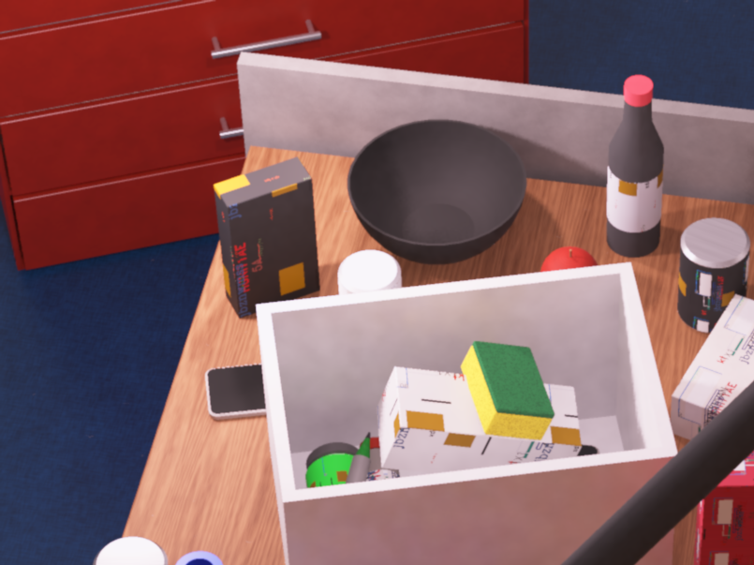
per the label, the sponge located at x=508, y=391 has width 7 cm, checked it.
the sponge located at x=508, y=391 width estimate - 7 cm
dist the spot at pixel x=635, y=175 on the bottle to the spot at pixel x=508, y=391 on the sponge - 39 cm
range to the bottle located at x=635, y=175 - 325 cm
